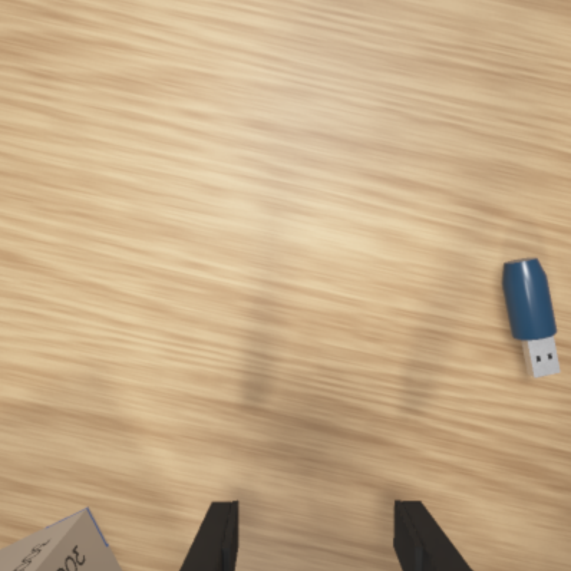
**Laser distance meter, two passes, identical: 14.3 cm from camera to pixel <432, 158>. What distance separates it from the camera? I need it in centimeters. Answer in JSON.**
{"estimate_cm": 14.3}

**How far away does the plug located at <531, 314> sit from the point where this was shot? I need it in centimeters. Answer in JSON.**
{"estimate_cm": 13.4}

